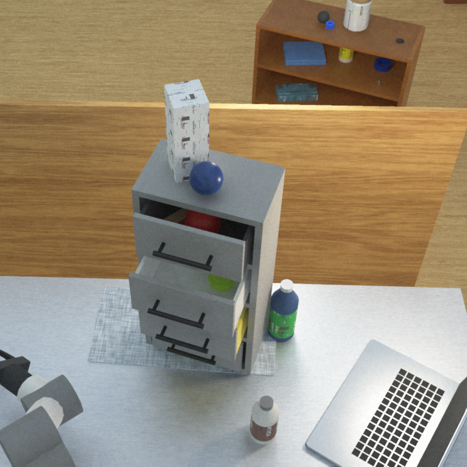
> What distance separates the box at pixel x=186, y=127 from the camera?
143cm.
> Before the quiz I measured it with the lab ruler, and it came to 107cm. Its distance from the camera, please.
107cm.
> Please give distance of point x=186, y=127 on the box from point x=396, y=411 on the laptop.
64cm.
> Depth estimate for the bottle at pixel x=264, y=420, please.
124cm.
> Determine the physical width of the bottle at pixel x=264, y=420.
4cm.
